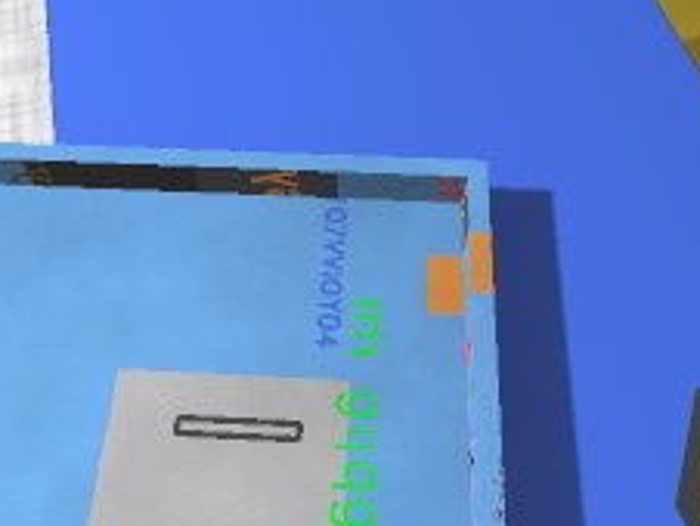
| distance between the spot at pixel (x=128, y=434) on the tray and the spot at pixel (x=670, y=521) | 14 centimetres |
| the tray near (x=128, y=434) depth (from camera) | 24 centimetres |
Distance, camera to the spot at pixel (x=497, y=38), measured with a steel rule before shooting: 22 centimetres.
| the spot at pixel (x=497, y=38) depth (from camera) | 22 centimetres |
